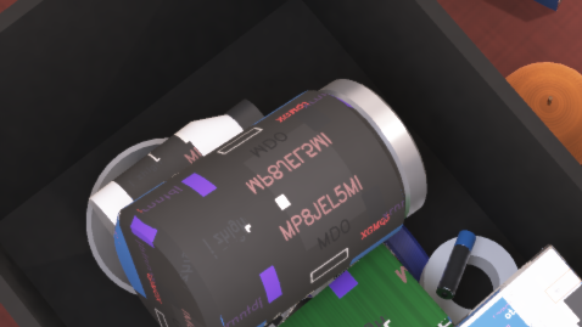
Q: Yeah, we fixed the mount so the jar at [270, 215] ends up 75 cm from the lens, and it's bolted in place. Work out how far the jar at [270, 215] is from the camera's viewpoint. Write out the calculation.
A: Depth ≈ 75.0 cm (as stated)
There's nothing to calculate: the depth is 75.0 cm.
